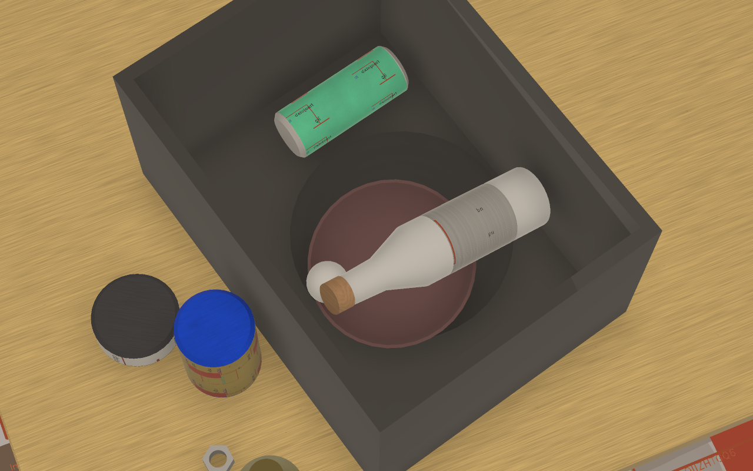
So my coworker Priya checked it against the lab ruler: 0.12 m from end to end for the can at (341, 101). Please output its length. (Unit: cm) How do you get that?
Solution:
Actual size = 12.0 cm (given)
Answer: 12.0 cm
